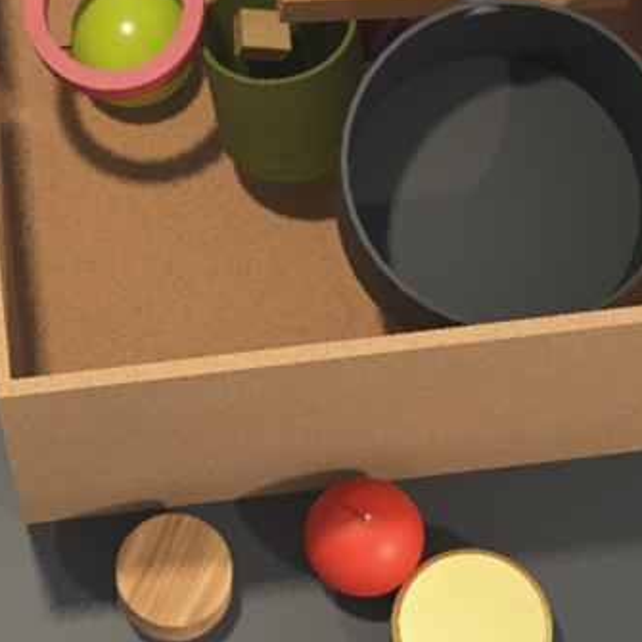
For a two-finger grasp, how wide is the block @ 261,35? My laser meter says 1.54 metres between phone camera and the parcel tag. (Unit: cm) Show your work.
Distance ≈ 146.8 cm
Edges: (234, 34), (288, 34)
Apparent size = 288 - 234 = 54 px
Focal length ≈ 2670 px
True size = distance × apparent size / focal length = 146.8 × 54 / 2670 = 3.0 cm
